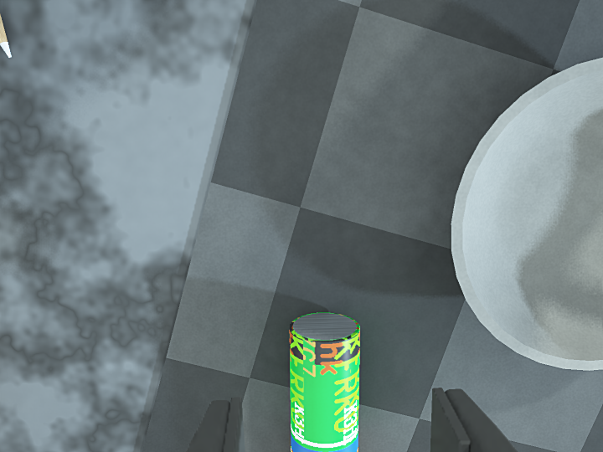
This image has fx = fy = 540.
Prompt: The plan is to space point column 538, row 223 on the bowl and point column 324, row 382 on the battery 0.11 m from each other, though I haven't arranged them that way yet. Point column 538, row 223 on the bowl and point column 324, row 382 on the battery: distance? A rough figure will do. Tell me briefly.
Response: Estimated: 0.08 m.

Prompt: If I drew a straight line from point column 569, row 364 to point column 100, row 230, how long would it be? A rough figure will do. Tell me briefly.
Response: Close to 0.14 m.

